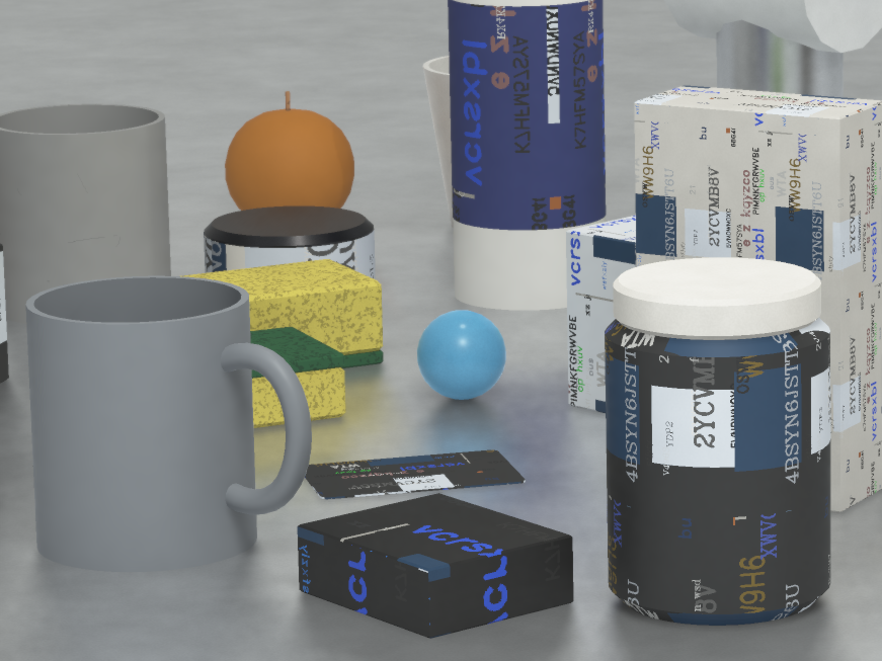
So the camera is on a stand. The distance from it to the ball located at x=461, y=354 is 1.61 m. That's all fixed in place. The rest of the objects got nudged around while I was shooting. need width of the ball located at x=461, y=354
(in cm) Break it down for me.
Depth = 161.0 cm (given)
Opposite edges: (417, 354), (505, 354)
Span in the image = 505 − 417 = 88 px
Focal length ≈ 4110 px
Actual span = depth × span in the image ÷ focal length = 161.0 × 88 ÷ 4110 = 3.4 cm
